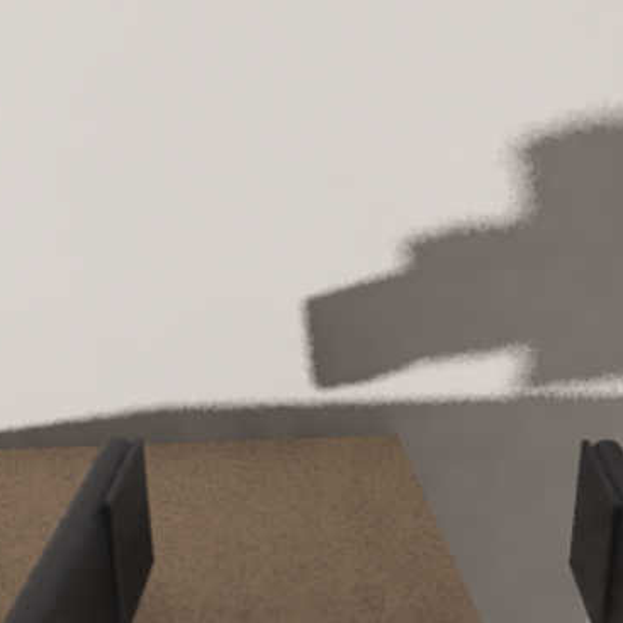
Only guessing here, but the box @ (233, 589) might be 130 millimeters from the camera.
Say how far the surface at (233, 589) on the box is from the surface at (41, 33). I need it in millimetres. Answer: 98 millimeters
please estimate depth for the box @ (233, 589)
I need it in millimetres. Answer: 145 millimeters
